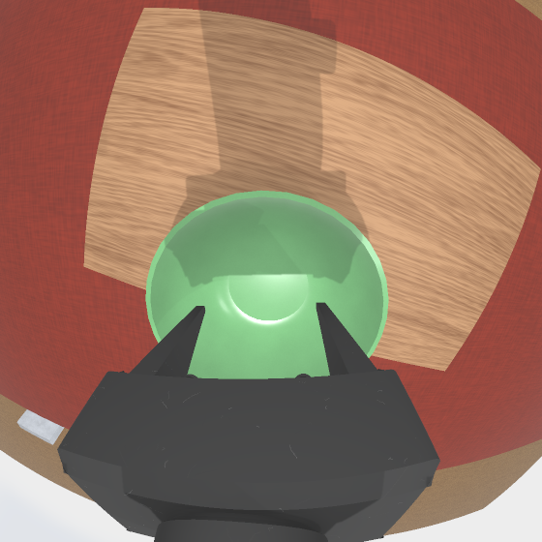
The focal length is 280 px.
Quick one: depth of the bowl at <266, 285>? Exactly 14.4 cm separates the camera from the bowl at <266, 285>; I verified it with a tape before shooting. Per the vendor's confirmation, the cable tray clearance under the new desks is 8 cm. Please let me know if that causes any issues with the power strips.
14.4 cm.
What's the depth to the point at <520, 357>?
16.6 cm from the camera.
